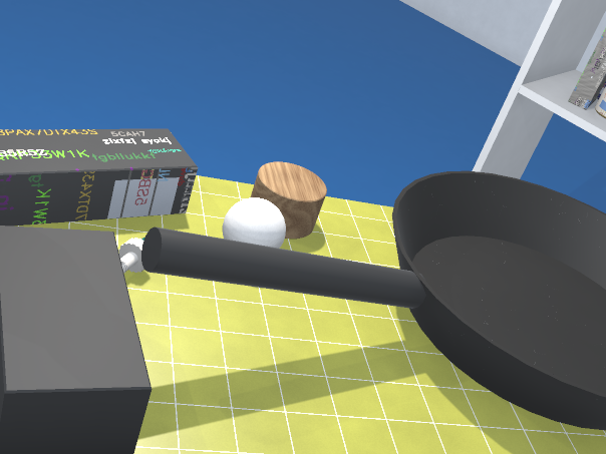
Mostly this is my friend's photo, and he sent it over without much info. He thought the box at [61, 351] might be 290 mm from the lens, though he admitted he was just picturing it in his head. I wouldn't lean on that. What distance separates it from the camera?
About 348 mm

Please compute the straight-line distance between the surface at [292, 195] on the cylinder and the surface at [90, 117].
About 1889 mm

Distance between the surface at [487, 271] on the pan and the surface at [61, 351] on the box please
About 345 mm

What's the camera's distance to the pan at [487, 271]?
About 602 mm

